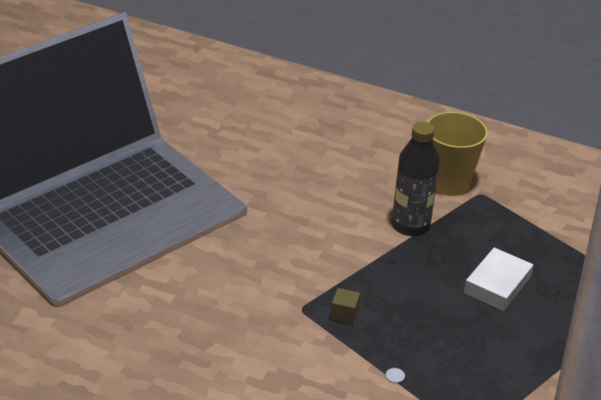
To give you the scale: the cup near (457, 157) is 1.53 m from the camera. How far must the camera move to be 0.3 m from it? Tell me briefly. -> Going by the figure you gave, it's 1.23 m.
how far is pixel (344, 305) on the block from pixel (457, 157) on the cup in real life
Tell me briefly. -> 0.27 m
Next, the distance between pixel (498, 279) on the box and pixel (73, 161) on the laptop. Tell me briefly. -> I get 0.53 m.
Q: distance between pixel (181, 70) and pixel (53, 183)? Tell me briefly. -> It comes to 0.31 m.
